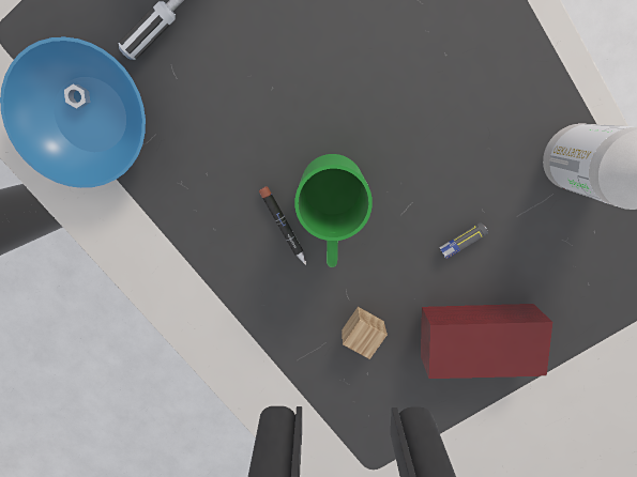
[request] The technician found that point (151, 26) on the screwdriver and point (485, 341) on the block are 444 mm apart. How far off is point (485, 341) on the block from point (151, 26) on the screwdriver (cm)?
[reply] 44.4 centimeters
